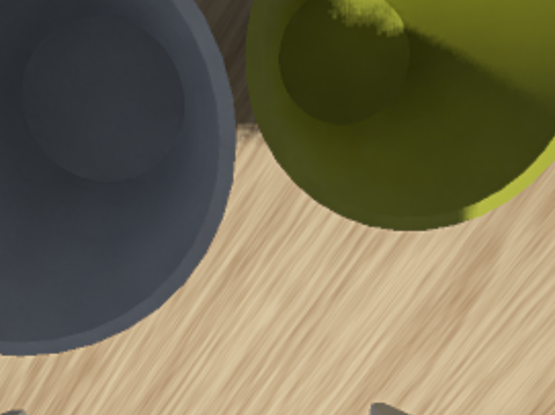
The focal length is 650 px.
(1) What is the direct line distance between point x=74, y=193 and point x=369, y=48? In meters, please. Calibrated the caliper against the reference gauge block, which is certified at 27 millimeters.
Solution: 0.107 m
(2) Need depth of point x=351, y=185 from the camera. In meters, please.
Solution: 0.154 m
